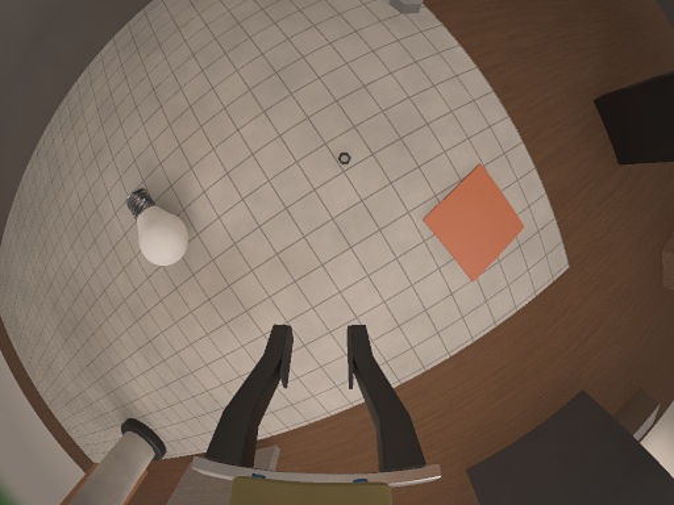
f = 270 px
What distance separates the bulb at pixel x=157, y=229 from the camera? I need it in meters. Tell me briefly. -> I'd estimate 0.19 m.
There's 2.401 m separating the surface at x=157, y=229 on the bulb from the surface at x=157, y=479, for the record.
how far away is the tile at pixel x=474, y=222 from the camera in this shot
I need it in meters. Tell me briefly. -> It's 0.222 m away.
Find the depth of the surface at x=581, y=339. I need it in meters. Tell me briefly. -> It's 0.885 m away.
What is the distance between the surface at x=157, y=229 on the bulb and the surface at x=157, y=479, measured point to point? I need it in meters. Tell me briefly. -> Using the given value, 2.401 m.
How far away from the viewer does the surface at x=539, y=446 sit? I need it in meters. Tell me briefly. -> That's 0.861 m.
